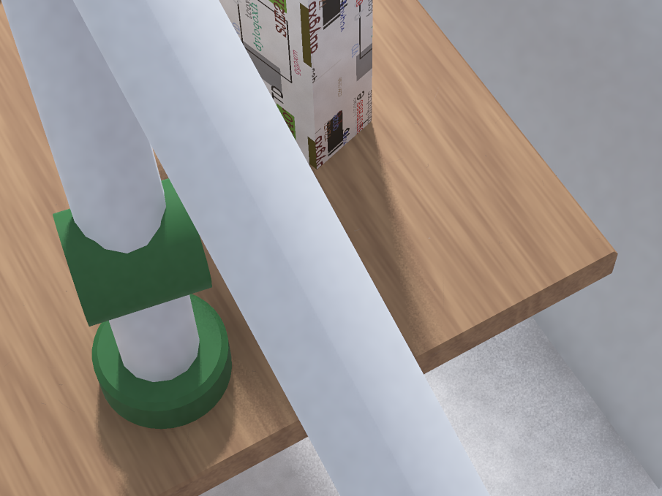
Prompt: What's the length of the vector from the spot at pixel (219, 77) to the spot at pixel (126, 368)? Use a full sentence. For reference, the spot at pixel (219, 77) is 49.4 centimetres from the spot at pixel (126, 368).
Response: Going straight from the spot at pixel (219, 77) to the spot at pixel (126, 368) covers 49.4 centimetres.

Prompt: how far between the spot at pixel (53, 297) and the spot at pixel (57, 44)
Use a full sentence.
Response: The 3D distance between the spot at pixel (53, 297) and the spot at pixel (57, 44) comes to 40.1 centimetres.

